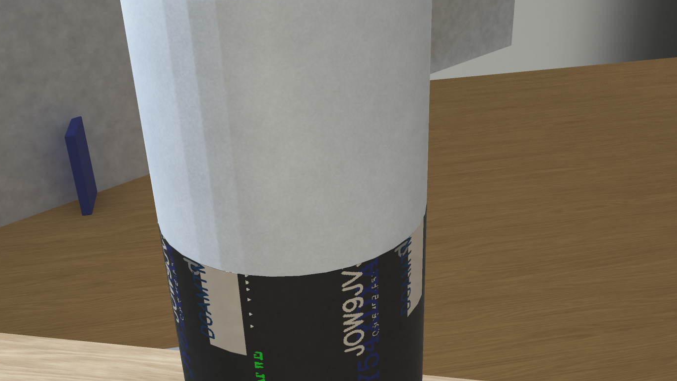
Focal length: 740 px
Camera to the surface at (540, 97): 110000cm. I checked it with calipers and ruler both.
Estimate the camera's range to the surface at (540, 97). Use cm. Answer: I think there's been a mix-up: it looks like 462.4cm, not 110000cm.
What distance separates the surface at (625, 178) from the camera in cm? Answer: 361.6cm from the camera.
